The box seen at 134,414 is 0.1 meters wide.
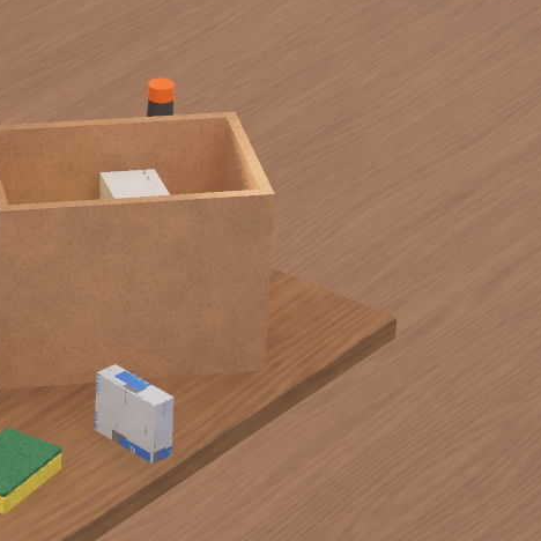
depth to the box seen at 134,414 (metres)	3.7
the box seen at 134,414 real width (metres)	0.1
